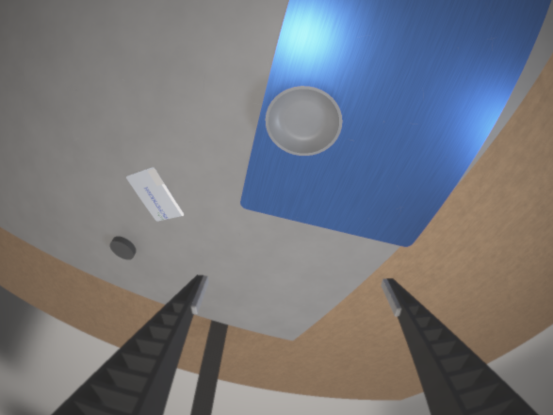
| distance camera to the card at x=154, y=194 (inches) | 14.5 |
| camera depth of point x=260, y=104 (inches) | 10.9 |
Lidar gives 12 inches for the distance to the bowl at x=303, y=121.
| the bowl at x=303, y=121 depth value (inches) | 12 |
